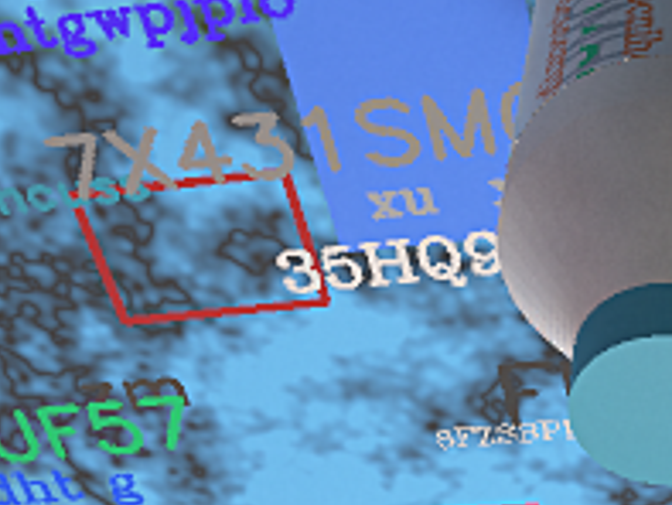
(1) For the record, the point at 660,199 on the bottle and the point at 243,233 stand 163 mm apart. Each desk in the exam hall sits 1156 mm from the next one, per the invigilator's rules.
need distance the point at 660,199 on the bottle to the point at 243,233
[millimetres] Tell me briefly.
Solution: Straight-line distance, the point at 660,199 on the bottle to the point at 243,233: 163 mm.
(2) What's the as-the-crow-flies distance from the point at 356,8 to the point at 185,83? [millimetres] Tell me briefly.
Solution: Between the point at 356,8 and the point at 185,83, the distance is 43 mm.
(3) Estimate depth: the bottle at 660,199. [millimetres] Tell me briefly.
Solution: The z-distance from the camera to the bottle at 660,199 is 229 mm.
